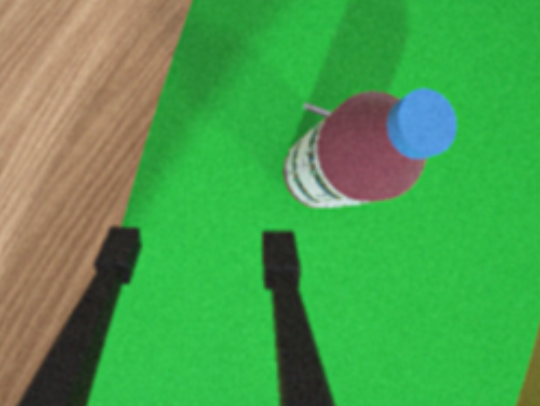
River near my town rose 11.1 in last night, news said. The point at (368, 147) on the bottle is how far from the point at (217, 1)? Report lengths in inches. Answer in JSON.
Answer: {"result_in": 9.8}
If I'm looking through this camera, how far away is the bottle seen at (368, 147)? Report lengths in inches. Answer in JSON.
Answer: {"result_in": 8.4}
